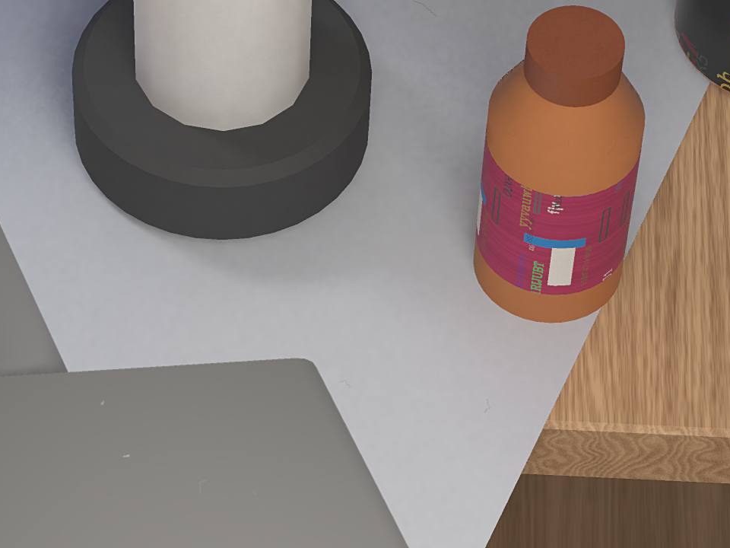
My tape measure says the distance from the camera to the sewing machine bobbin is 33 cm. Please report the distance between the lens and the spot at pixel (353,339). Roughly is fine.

I'd say 108 cm.

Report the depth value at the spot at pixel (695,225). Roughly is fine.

Its depth is about 112 cm.

